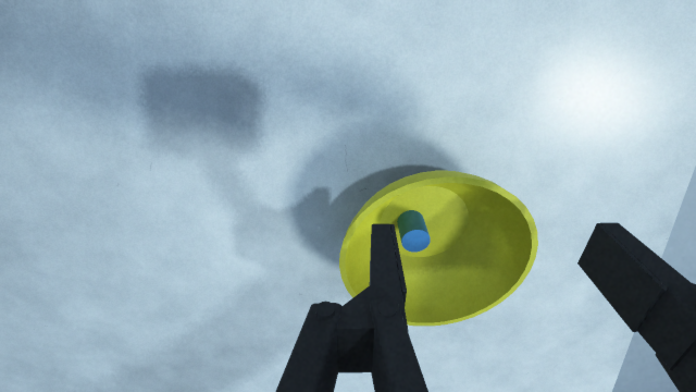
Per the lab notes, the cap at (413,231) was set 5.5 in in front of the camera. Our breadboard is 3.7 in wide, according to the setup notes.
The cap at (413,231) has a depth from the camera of 5.5 in.
